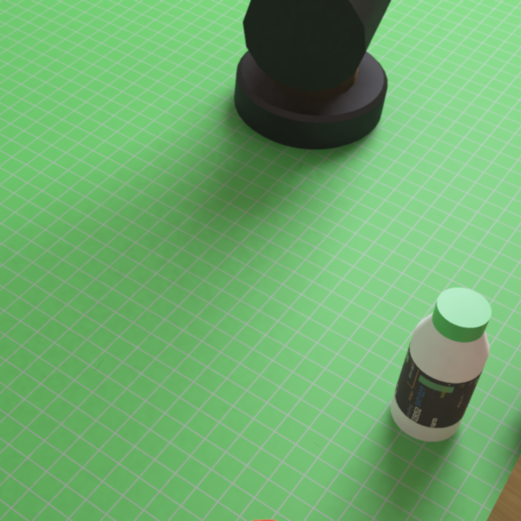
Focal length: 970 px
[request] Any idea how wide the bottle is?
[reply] Something like 4.3 cm.
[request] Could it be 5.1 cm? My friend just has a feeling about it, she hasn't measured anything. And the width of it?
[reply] Around 4.3 cm across.
